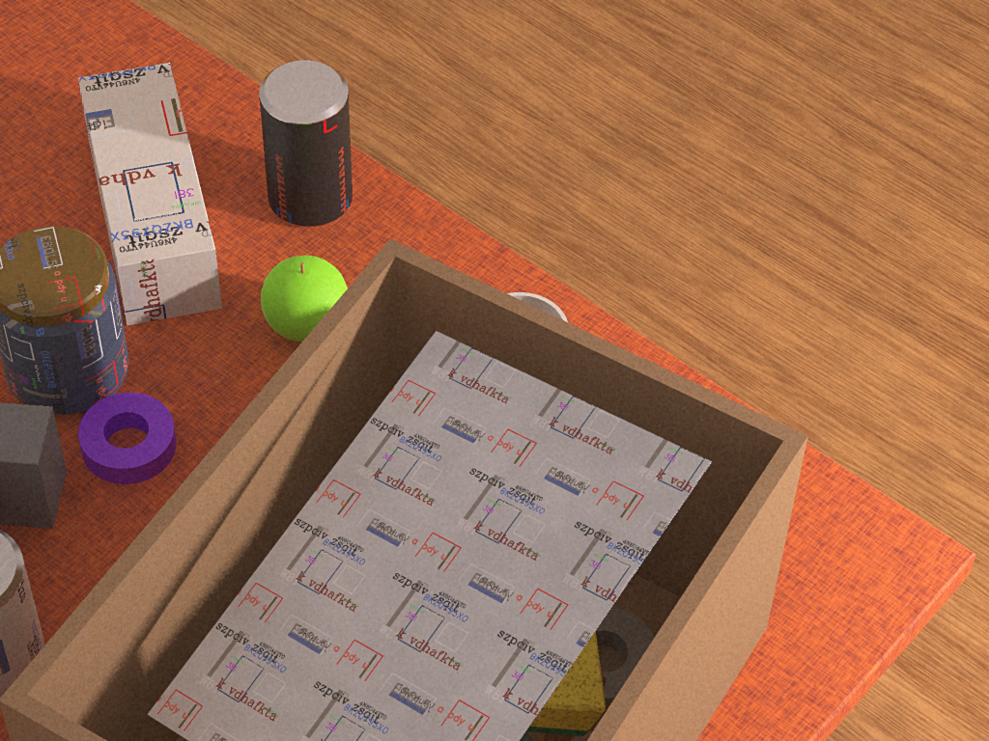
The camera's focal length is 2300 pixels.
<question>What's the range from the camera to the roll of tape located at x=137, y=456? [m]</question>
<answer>around 1.62 metres</answer>
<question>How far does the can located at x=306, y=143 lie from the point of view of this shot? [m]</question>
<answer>around 1.7 metres</answer>
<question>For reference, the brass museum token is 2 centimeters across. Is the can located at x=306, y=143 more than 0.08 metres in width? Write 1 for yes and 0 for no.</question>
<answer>0</answer>
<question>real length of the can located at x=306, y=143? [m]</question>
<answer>around 0.13 metres</answer>
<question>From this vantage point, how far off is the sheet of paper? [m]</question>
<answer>around 1.35 metres</answer>
